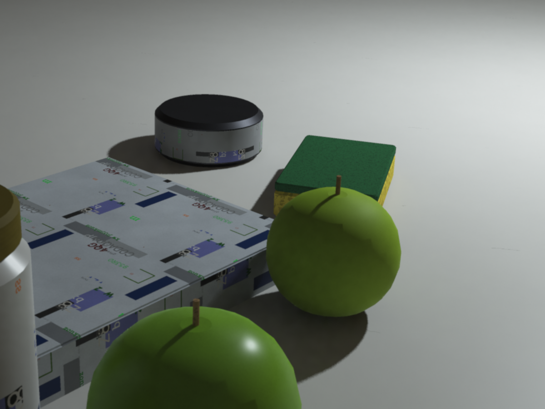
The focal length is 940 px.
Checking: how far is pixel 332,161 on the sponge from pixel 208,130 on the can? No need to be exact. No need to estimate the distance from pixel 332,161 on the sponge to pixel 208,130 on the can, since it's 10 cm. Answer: 10 cm.
